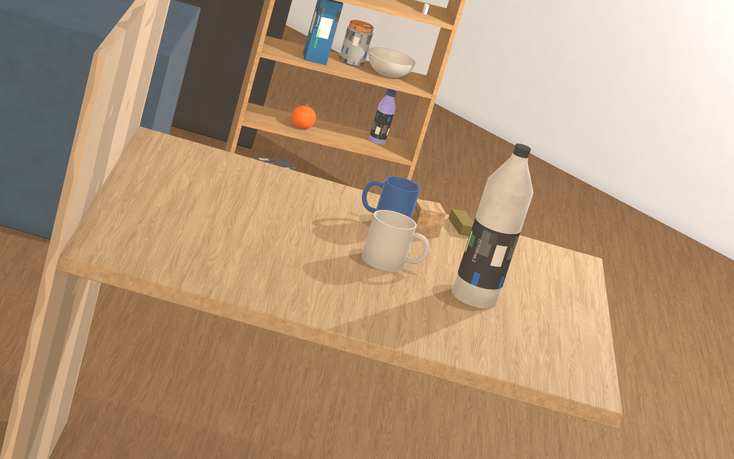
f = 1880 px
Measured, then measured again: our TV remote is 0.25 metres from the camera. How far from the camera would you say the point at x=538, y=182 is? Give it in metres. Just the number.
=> 6.64
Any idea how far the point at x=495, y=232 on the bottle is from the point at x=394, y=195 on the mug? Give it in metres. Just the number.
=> 0.32
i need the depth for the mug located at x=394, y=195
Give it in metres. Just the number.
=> 3.7
